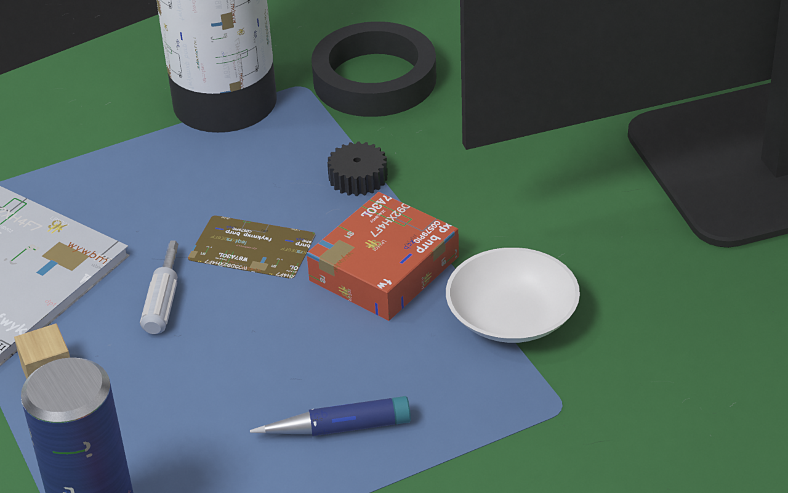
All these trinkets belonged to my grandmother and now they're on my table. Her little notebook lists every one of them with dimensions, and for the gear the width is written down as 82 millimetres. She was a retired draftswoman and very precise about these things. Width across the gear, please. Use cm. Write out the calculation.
True size ≈ 8.2 cm (as stated)
So the width is 8.2 cm.
